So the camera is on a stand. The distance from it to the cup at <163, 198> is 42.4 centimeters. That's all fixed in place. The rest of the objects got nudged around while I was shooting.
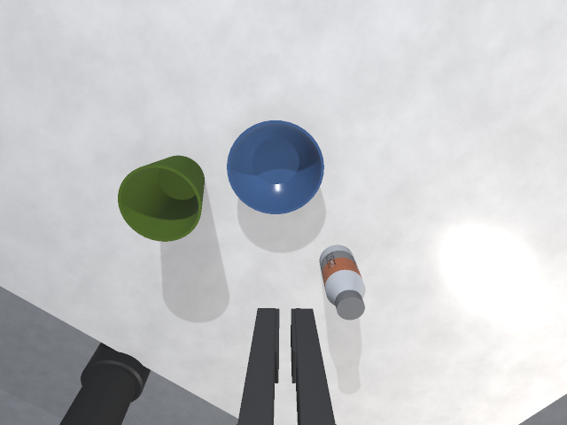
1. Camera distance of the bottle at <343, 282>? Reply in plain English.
The camera is 39.9 centimeters from the bottle at <343, 282>.
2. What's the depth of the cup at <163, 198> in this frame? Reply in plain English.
The answer is 42.4 centimeters.
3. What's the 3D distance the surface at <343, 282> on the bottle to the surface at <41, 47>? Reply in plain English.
I get 40 centimeters.
